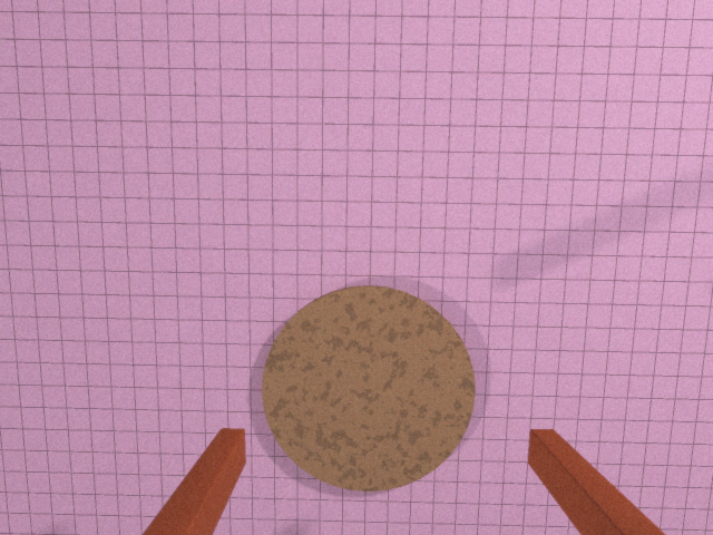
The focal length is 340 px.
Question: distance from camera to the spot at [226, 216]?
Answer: 138 mm.

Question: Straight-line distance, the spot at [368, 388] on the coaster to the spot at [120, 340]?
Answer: 106 mm.

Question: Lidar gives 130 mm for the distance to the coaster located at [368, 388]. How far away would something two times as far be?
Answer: 260 mm.

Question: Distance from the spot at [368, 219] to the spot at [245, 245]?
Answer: 48 mm.

